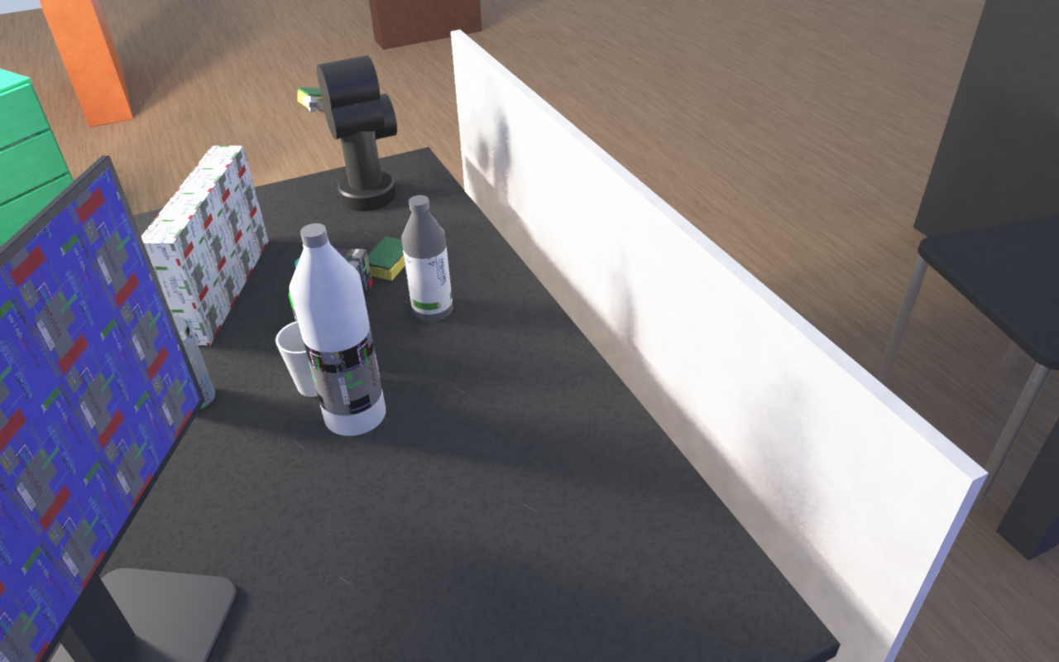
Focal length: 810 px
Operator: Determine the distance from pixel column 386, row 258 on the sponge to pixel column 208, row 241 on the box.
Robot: Straight line: 29.4 cm.
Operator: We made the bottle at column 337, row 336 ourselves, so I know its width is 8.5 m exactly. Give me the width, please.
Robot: That 8.5 m doesn't fit this picture. I'd estimate 8.5 cm.
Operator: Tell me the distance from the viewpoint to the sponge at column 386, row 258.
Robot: The sponge at column 386, row 258 sits about 142.6 cm away.
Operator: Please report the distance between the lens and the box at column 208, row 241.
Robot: I'd say 128.5 cm.
